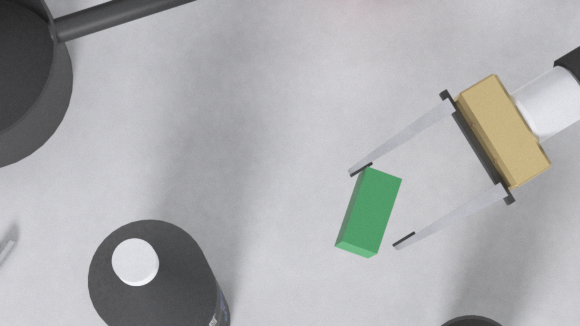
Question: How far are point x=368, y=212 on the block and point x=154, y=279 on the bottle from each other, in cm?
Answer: 22.4

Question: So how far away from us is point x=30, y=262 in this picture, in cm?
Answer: 133.9

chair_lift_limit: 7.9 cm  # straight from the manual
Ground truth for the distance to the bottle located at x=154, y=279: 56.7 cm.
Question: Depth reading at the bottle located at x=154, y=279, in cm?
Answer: 56.7

